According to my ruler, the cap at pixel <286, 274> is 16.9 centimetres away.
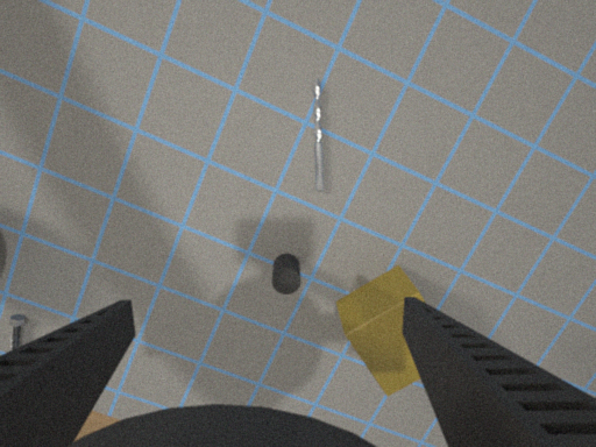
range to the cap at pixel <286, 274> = 16.9 centimetres
